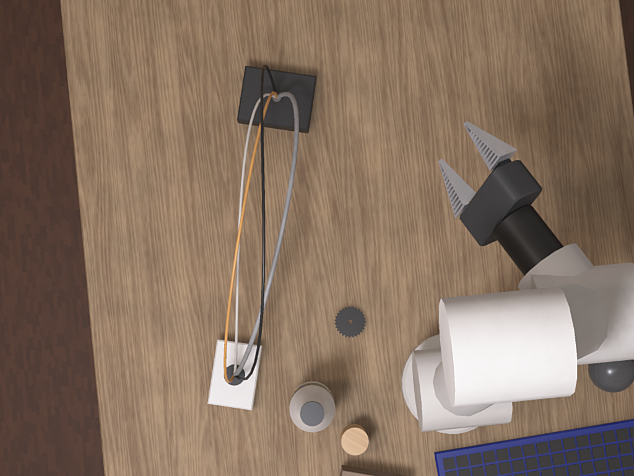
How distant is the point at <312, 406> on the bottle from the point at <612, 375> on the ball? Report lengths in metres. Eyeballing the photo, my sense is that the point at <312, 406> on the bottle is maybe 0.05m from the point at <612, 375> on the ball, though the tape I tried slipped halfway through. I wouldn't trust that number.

0.44m

